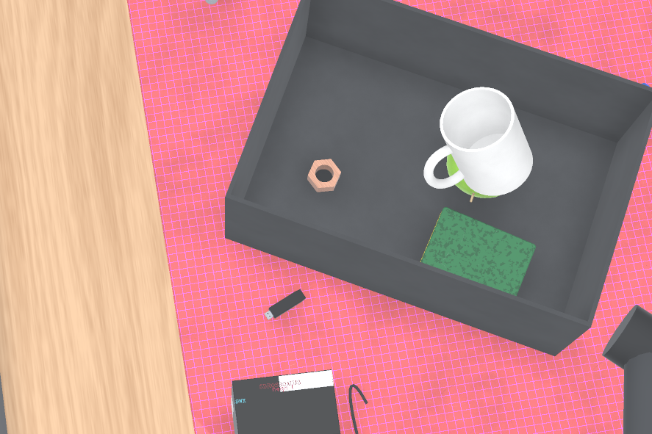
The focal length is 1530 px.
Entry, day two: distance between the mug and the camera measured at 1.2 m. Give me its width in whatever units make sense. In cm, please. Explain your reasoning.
Distance from the camera ≈ 120.0 cm (from the question)
Endpoints: (442, 135), (528, 147)
Size in the image = sqrt((528 - 442)^2 + (147 - 135)^2) = 87 px
Actual size = distance from the camera * size in the image / focal length = 120.0 * 87 / 1530 = 6.8 cm
